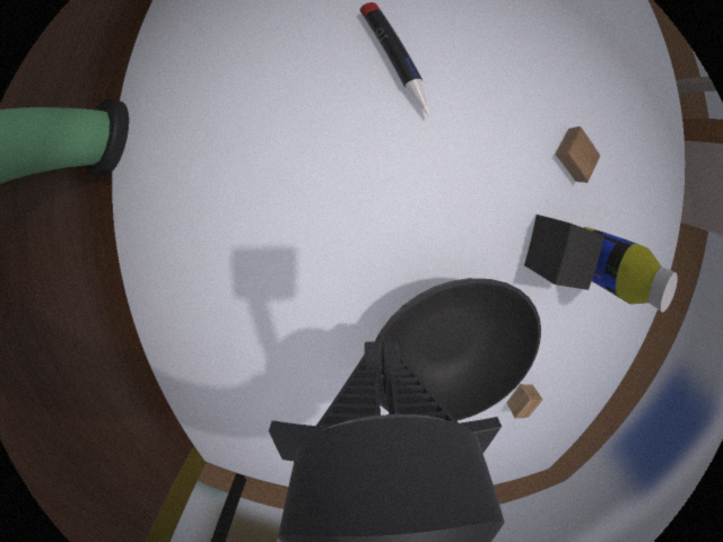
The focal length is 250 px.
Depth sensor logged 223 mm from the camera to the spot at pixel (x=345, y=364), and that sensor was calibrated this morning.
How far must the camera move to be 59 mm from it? 164 mm
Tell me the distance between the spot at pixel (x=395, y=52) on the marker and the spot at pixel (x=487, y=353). 260 mm
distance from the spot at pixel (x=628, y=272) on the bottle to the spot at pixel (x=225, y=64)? 358 mm
